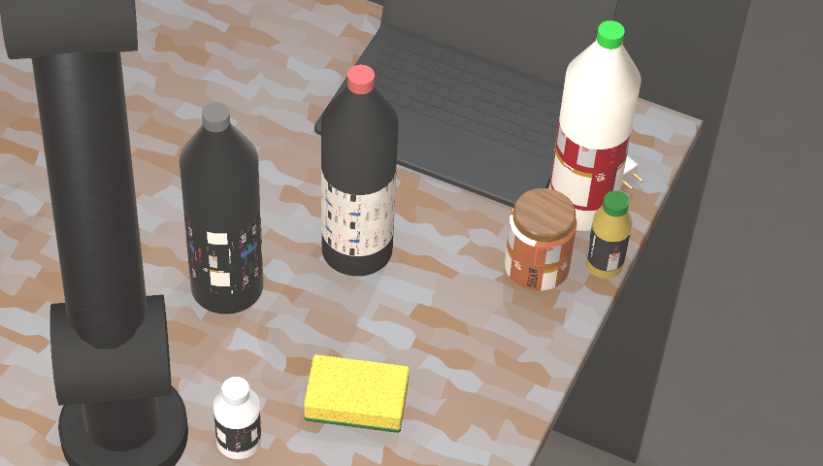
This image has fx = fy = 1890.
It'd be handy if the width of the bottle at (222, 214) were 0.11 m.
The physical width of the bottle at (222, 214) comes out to 0.09 m.
